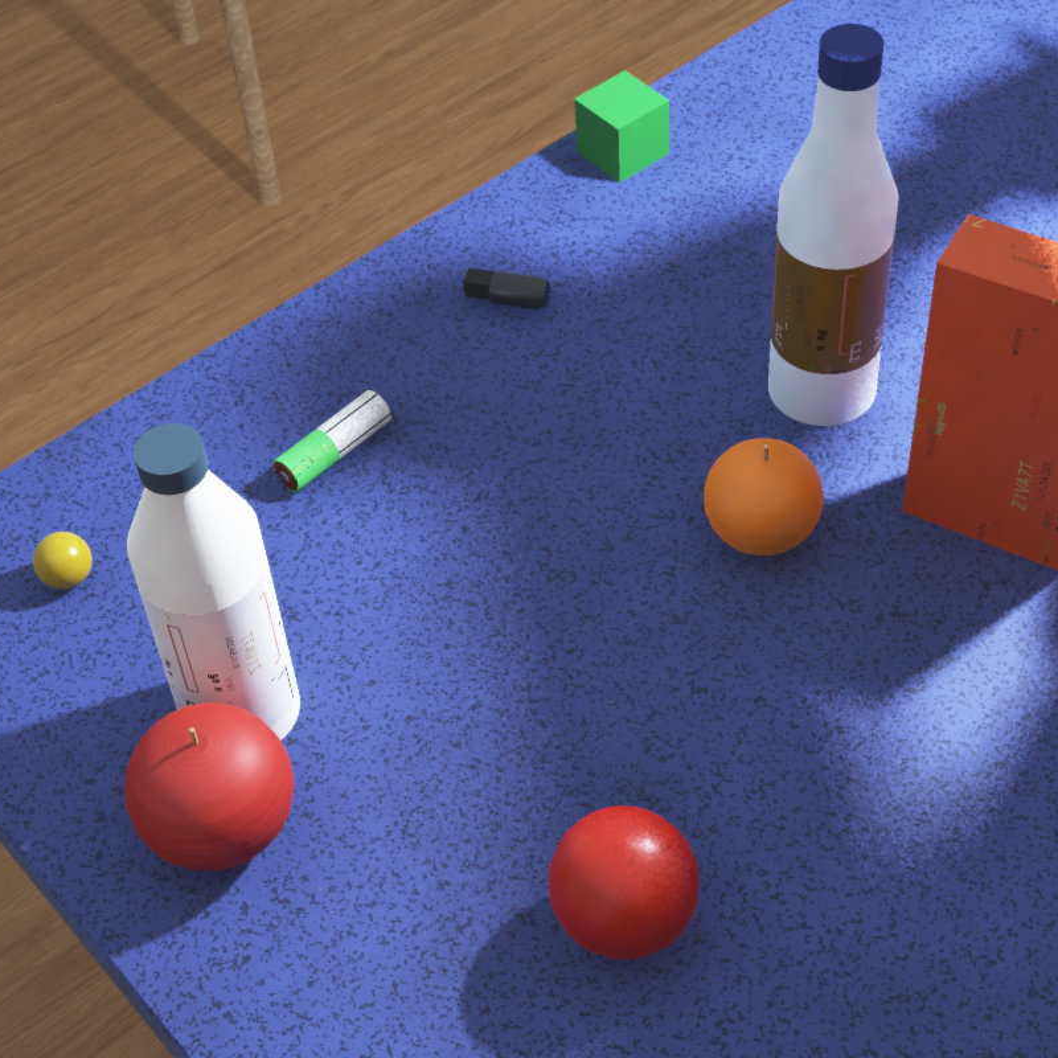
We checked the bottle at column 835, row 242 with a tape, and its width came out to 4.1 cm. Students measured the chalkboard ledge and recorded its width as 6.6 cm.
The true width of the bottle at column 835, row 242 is 4.1 cm.
